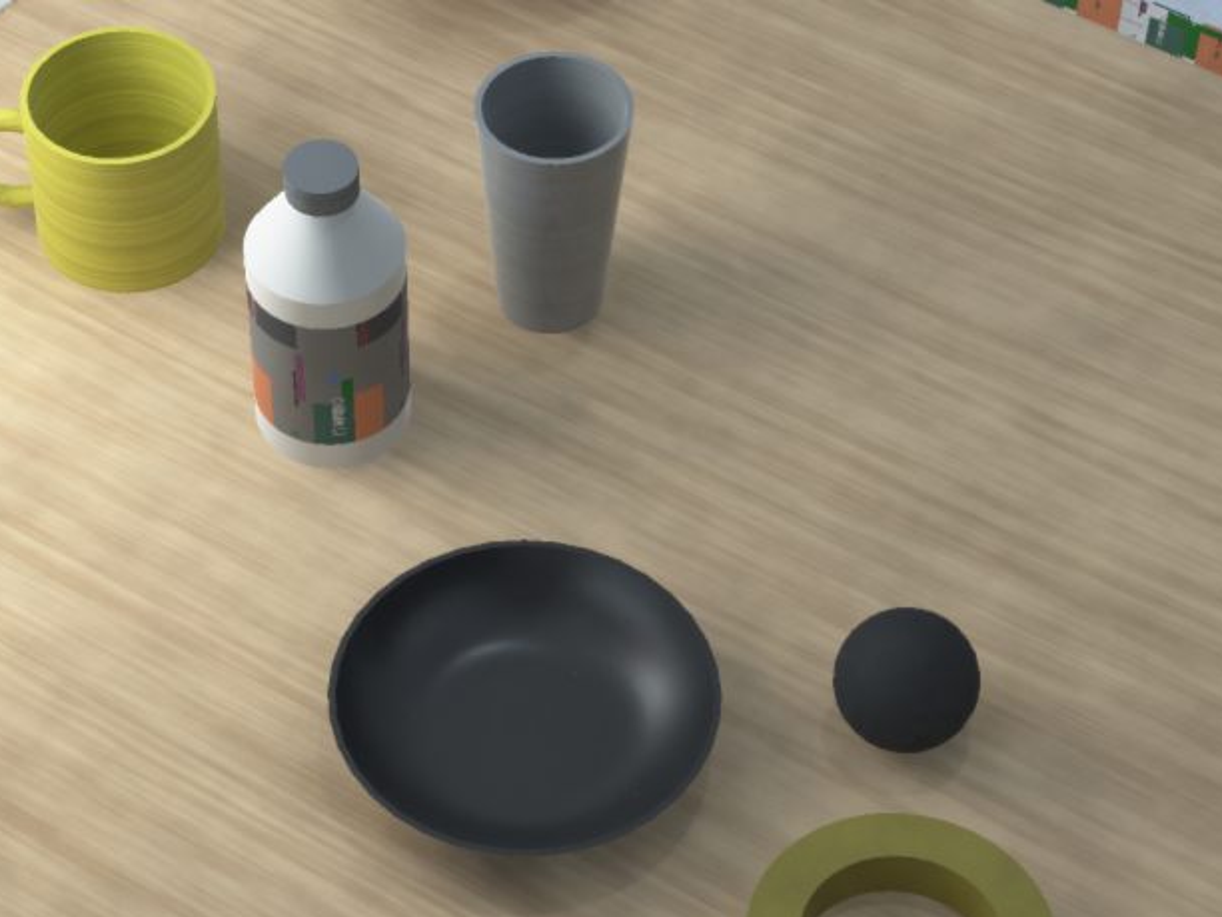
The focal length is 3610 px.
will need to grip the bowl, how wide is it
15 cm
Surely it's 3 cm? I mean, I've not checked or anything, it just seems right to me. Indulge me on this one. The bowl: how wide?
15 cm
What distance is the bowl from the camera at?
143 cm
